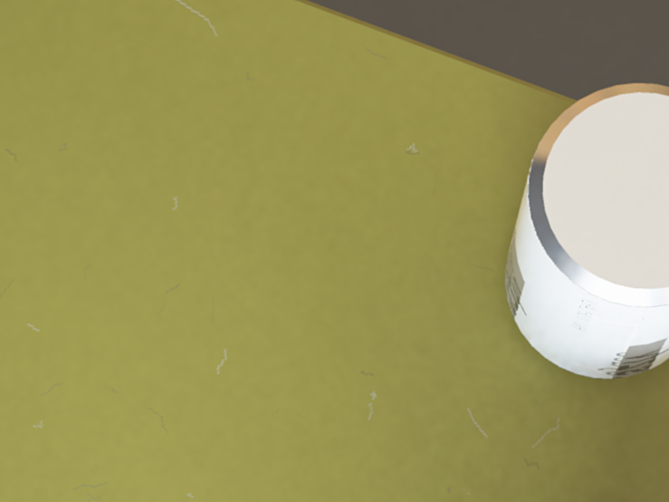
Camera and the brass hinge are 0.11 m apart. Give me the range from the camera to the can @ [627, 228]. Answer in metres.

0.746m

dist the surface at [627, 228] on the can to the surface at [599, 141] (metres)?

0.027m

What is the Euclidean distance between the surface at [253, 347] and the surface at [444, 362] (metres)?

0.062m

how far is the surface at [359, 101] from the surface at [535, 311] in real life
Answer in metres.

0.11m

